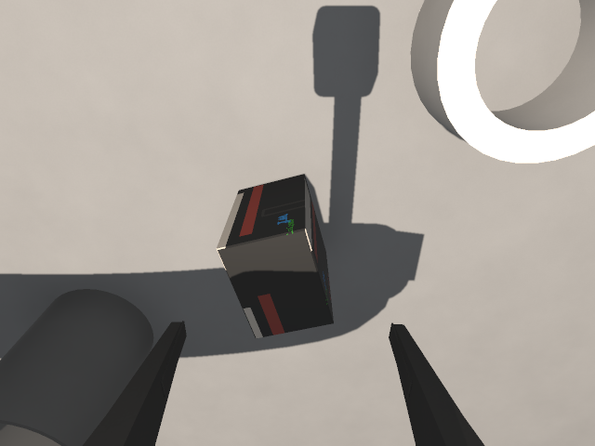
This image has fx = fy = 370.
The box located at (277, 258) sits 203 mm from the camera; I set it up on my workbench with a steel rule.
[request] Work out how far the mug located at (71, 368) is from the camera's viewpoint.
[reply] 254 mm.
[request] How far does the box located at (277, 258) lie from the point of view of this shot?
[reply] 203 mm.
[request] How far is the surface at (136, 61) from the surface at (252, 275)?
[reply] 153 mm.
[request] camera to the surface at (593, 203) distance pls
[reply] 276 mm.
